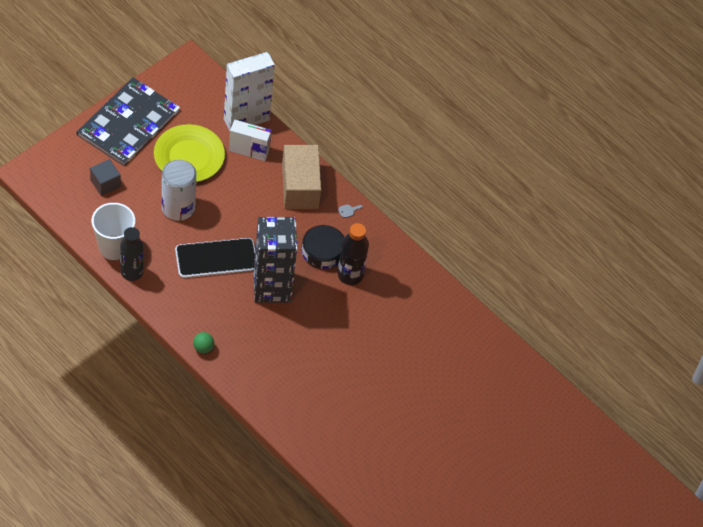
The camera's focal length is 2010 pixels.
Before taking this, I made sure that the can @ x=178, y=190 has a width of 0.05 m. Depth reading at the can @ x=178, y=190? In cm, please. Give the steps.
True size = 5.0 cm (your figure)
Edges: (162, 190), (195, 190)
Apparent size = 195 - 162 = 33 px
Depth = focal length × true size / apparent size = 2010 × 5.0 / 33 = 304.5 cm
